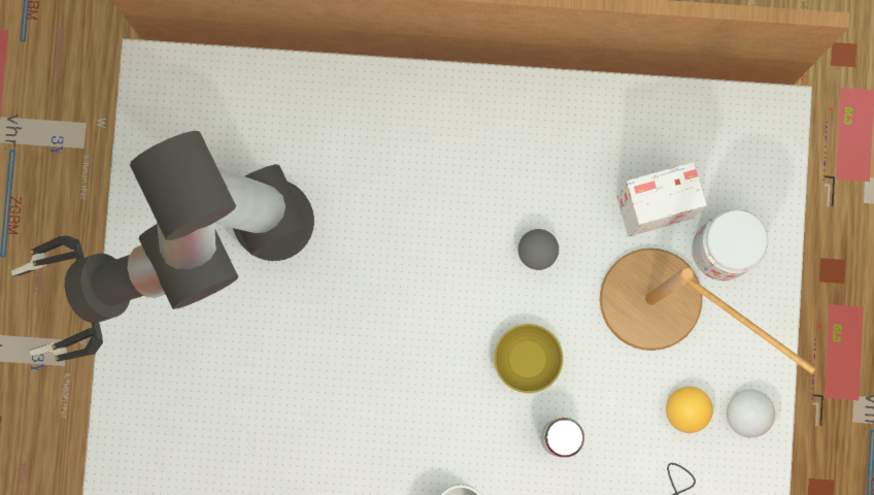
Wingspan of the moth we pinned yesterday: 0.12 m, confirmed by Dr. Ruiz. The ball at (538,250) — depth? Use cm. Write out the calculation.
True size ≈ 5.5 cm
Endpoints: (524, 263), (552, 235)
Size in the image = √((552 - 524)² + (263 - 235)²) = 40 px
Focal length ≈ 2020 px
Depth = focal length × true size / size in the image = 2020 × 5.5 / 40 = 277.8 cm
